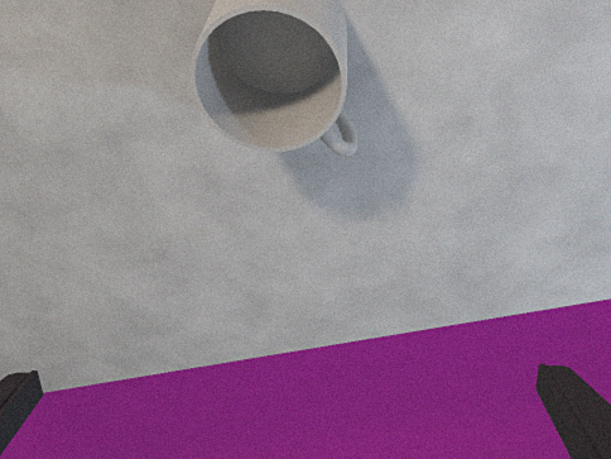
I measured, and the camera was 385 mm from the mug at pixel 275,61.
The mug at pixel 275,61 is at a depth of 385 mm.
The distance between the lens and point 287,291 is 521 mm.
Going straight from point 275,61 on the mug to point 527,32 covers 154 mm.
